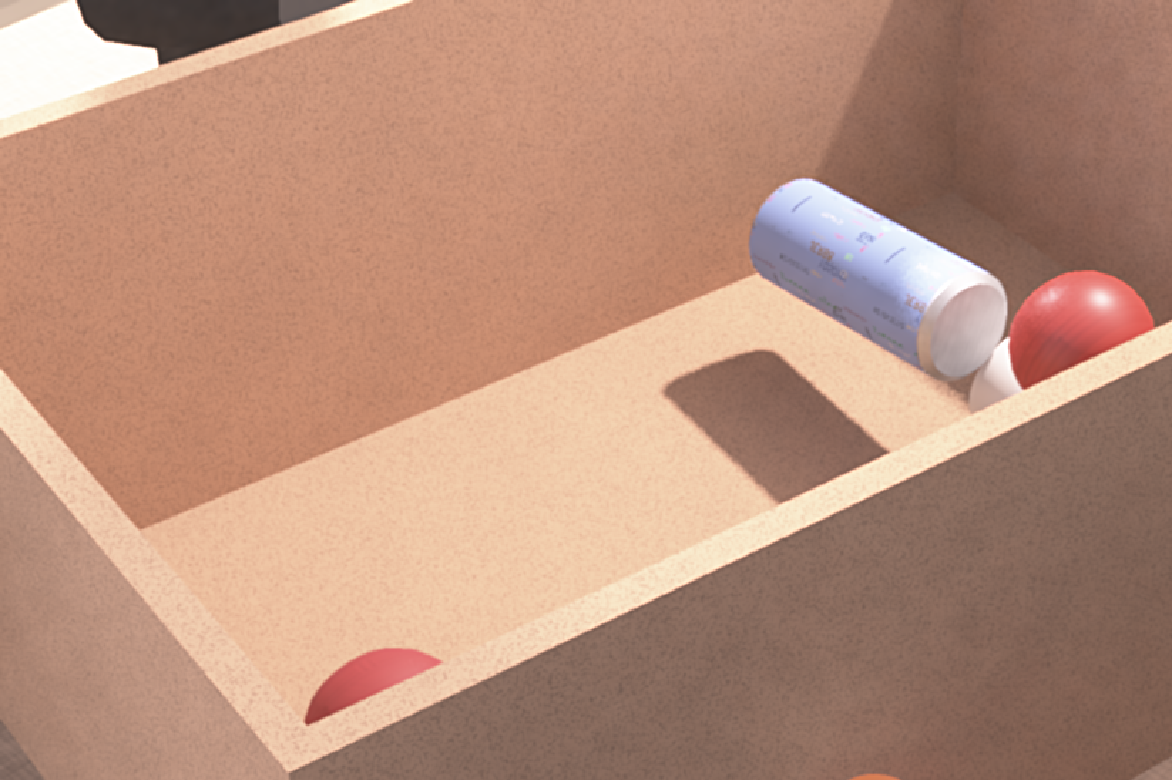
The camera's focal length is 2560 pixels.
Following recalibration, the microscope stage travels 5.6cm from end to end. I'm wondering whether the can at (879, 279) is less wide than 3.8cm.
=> no
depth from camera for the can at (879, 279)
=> The can at (879, 279) sits about 115.7cm away.
